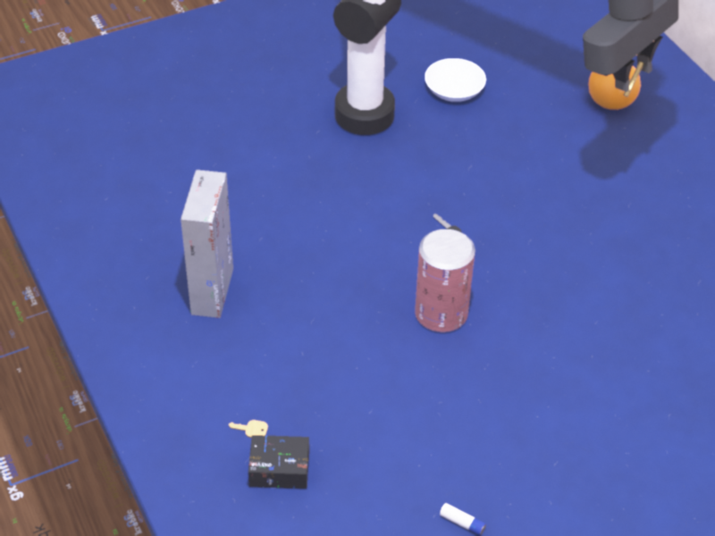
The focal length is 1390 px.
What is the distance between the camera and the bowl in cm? 204
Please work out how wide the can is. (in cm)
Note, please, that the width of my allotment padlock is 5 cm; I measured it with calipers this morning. 6
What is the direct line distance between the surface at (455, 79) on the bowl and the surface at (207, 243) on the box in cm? 58
